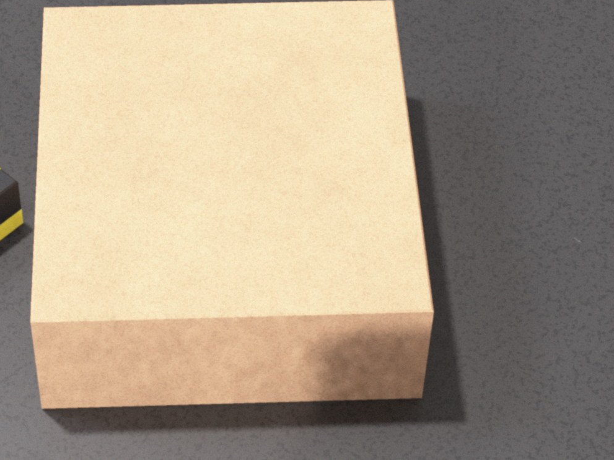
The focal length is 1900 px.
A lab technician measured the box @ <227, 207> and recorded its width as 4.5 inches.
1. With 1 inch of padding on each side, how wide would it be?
6.5 inches.
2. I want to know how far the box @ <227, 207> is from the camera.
22.3 inches.
